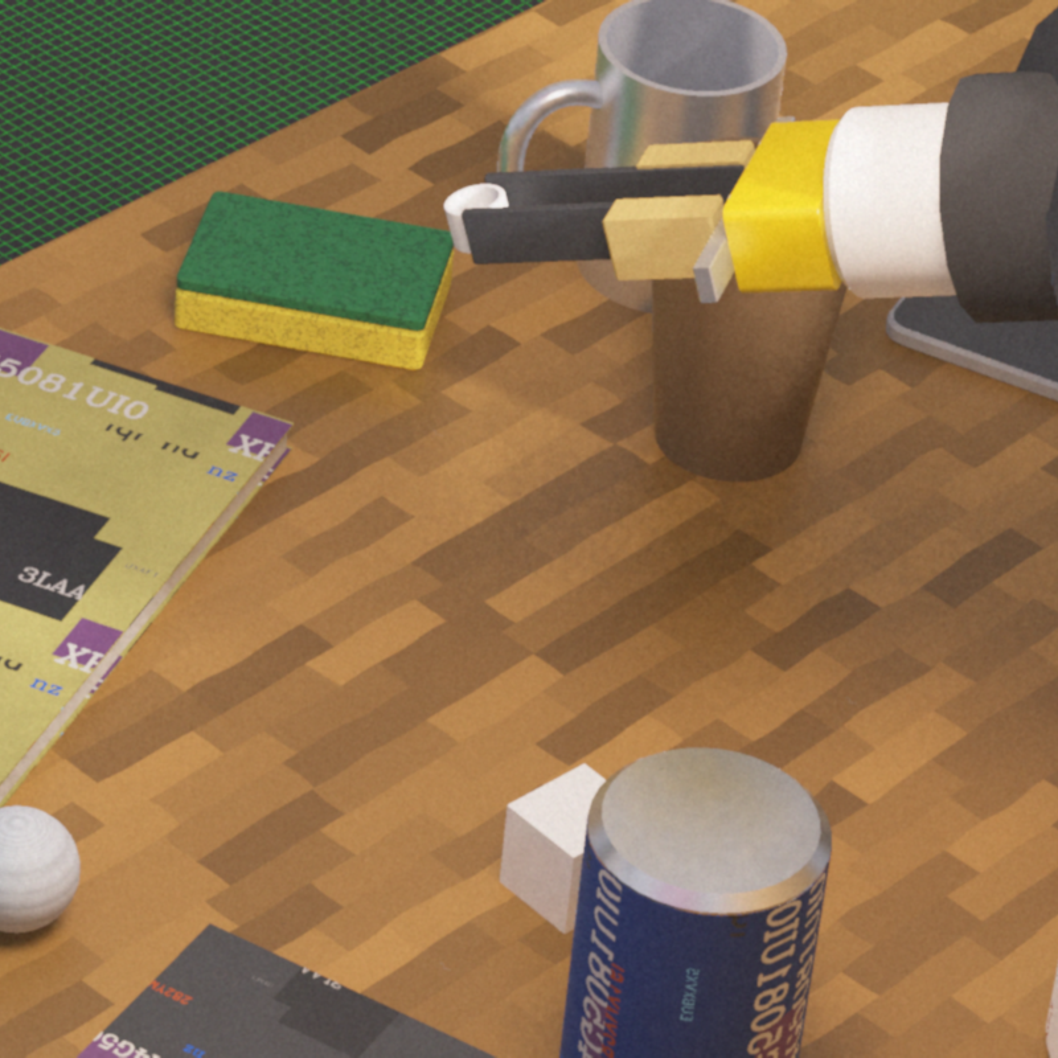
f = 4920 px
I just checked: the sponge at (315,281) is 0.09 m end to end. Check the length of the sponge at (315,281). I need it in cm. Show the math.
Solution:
Physical size = 9.0 cm, as given
So the length is 9.0 cm.
